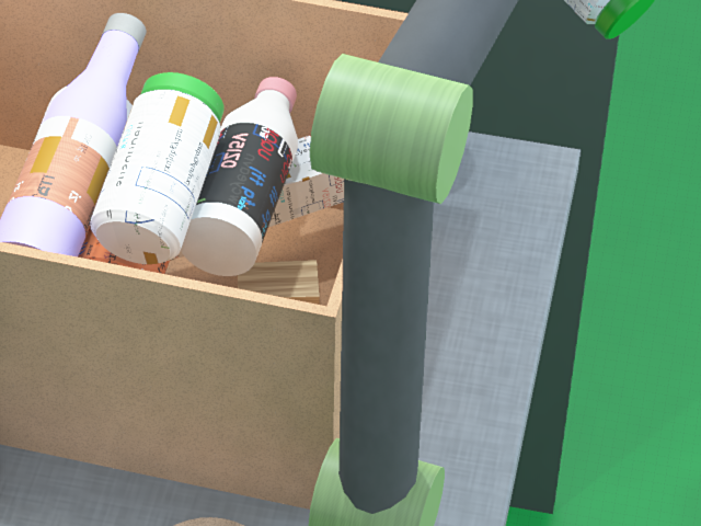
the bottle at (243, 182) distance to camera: 1.7 metres.
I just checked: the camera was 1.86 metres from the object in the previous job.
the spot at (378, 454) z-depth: 1.5 metres.
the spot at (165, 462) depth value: 1.72 metres.
